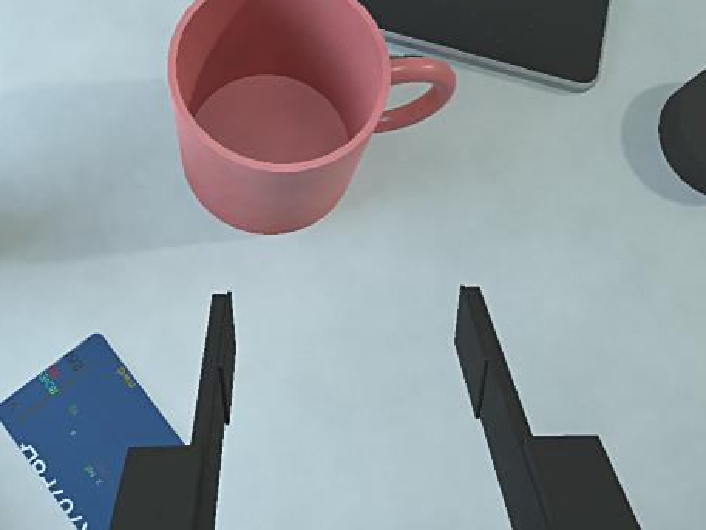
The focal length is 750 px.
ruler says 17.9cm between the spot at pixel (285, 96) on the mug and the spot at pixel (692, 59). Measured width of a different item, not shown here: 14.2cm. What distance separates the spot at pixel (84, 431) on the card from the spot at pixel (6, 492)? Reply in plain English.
The Euclidean distance from the spot at pixel (84, 431) on the card to the spot at pixel (6, 492) measures 3.1cm.
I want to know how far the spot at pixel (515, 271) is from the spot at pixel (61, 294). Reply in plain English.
The segment joining the spot at pixel (515, 271) and the spot at pixel (61, 294) has a length of 17.2cm.
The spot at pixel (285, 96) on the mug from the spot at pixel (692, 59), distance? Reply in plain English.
The straight-line distance between the spot at pixel (285, 96) on the mug and the spot at pixel (692, 59) is 17.9cm.
